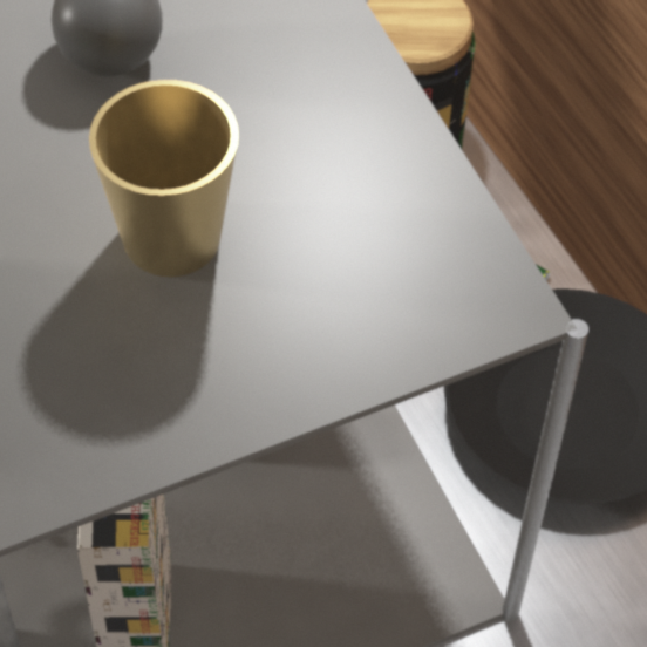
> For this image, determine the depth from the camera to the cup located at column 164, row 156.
35.3 inches
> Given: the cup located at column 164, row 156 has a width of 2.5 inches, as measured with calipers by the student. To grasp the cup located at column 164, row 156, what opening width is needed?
2.5 inches
